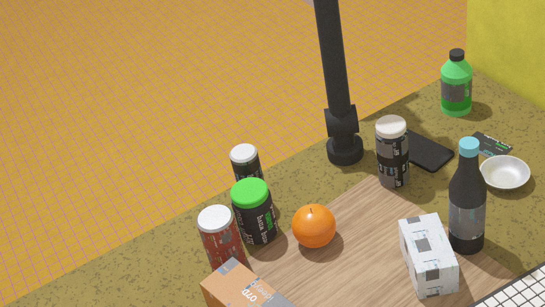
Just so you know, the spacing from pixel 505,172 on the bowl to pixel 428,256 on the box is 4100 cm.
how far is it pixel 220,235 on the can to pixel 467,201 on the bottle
Around 41 cm

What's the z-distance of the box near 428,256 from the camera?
Around 111 cm

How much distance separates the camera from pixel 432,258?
Around 110.6 cm

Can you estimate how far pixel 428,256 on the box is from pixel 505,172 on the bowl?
About 30.8 cm, going by the photo. Is 4100 cm a typo?

